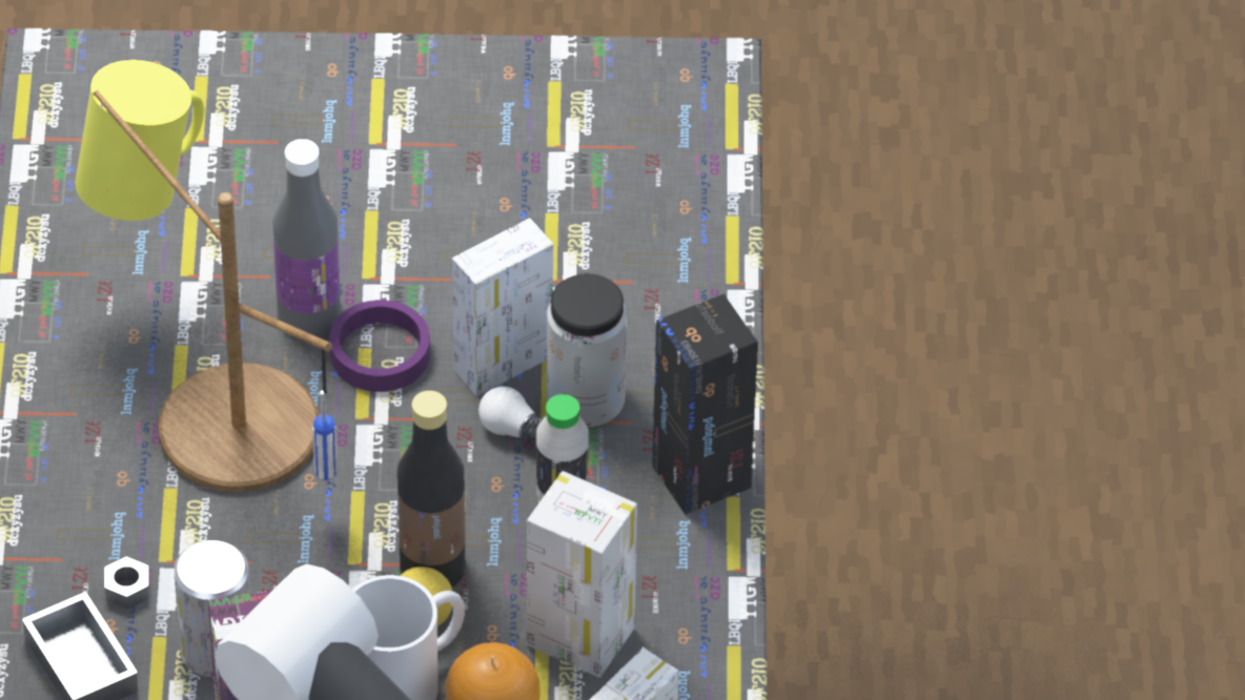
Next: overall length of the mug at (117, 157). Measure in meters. 0.14 meters
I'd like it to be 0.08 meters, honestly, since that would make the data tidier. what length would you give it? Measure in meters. 0.14 meters
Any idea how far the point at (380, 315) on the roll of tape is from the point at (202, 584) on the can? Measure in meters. 0.45 meters
